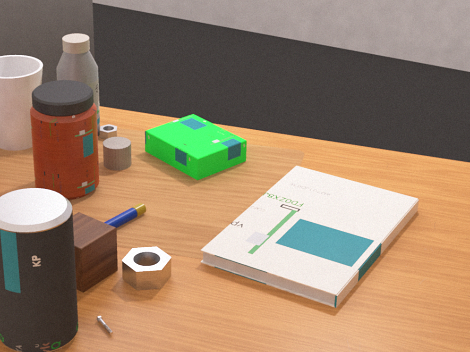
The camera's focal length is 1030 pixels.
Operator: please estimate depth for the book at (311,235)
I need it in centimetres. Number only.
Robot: 97.9
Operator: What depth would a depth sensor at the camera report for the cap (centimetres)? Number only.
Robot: 111.5
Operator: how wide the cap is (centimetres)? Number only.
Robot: 3
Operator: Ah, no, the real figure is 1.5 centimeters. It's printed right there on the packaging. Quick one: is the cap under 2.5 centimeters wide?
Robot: yep
